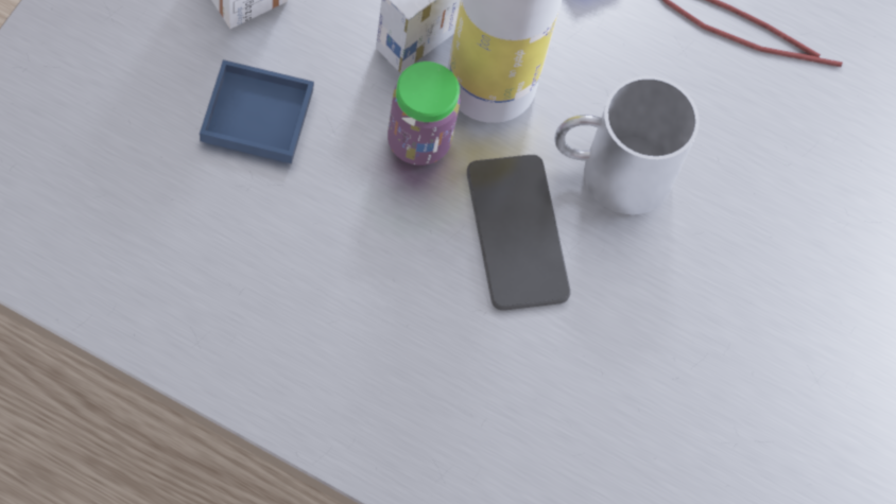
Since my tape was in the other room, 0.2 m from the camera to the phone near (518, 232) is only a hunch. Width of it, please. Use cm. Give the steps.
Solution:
Distance ~ 177.2 cm
Opposite edges: (479, 239), (556, 224)
Size in the image = sqrt((556 - 479)**2 + (239 - 224)**2) = 78 px
Focal length ~ 1910 px
Actual size = distance * size in the image / focal length = 177.2 * 78 / 1910 = 7.2 cm
